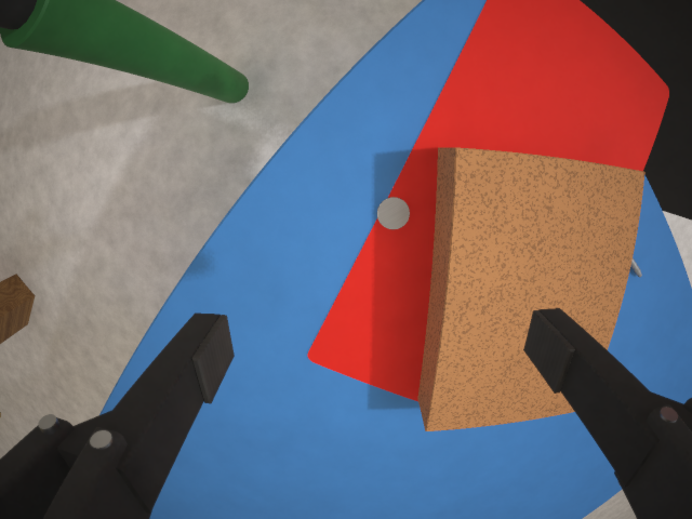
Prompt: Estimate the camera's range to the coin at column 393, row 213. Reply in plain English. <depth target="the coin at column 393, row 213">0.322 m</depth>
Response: That's 0.322 m.

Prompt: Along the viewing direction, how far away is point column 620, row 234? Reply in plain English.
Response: That's 0.265 m.

